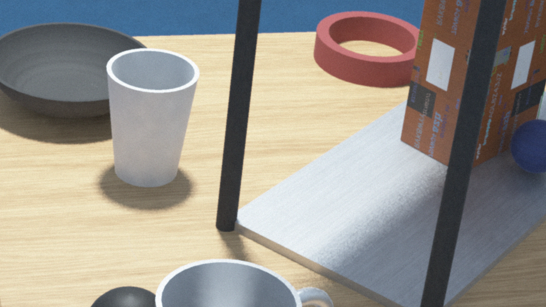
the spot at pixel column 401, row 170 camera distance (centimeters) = 107.1
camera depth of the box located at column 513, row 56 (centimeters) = 105.3
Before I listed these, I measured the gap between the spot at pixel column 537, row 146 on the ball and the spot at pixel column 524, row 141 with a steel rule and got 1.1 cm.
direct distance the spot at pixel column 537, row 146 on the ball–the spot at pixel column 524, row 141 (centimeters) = 1.1
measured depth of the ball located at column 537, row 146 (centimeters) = 108.9
